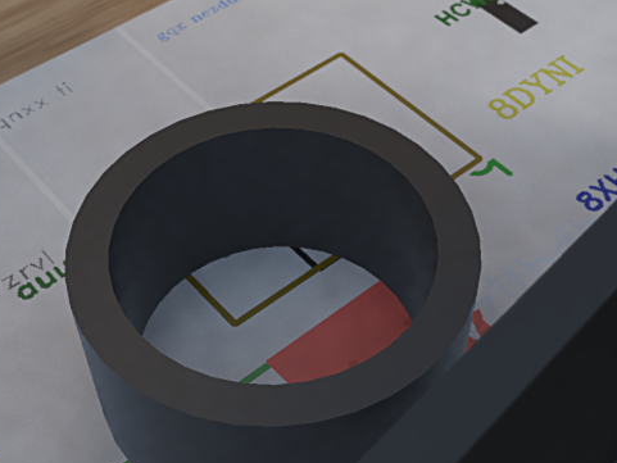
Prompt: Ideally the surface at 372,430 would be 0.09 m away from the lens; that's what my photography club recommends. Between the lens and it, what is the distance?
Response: 0.221 m

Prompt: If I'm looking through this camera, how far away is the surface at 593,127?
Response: 0.332 m

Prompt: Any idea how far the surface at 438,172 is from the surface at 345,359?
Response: 0.058 m

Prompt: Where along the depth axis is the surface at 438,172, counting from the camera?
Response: 0.254 m

